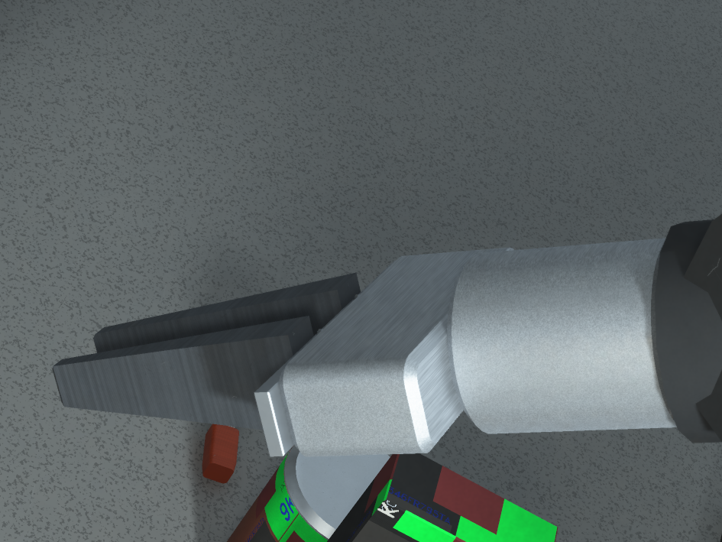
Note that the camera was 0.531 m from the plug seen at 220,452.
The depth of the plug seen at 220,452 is 0.531 m.
